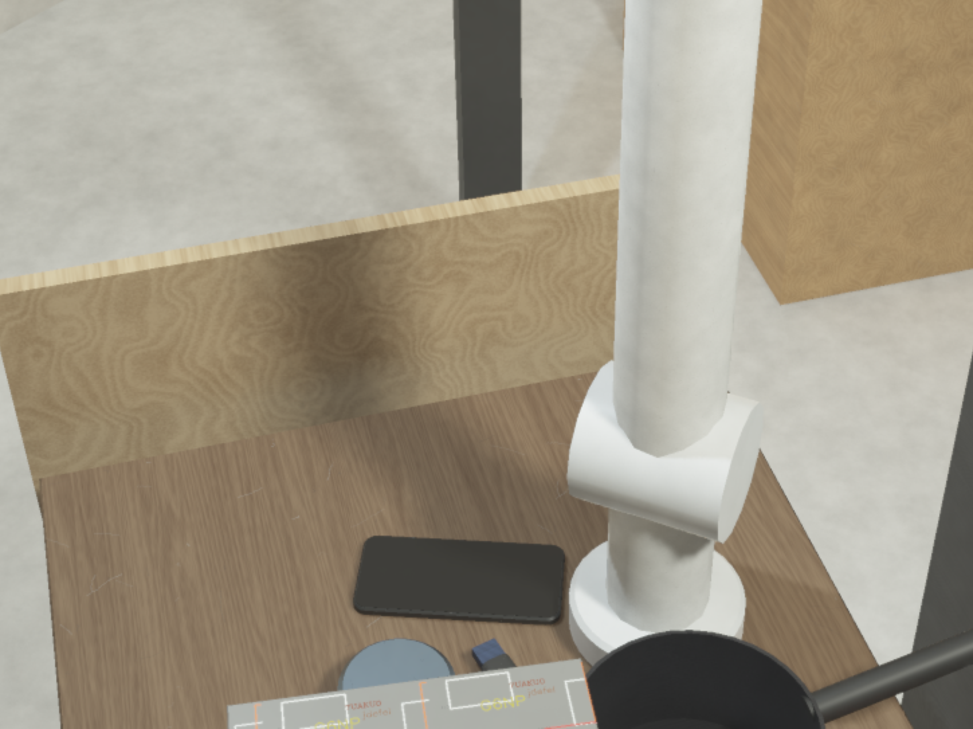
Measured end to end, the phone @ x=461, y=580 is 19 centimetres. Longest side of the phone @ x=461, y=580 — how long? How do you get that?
Actual size ≈ 19.0 cm (from the question)
So the length is 19.0 cm.
